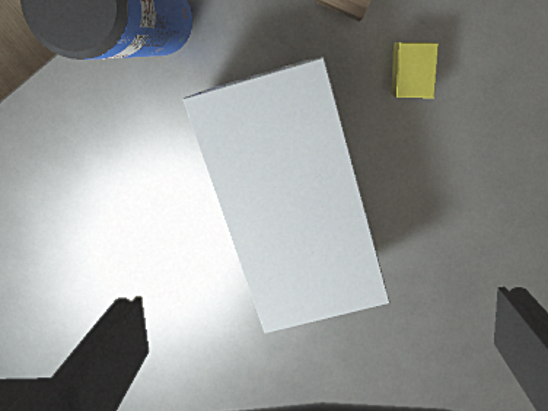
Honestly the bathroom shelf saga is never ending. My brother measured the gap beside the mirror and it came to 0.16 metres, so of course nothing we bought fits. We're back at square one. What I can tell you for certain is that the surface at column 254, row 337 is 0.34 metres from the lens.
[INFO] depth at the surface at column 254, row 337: 0.34 metres
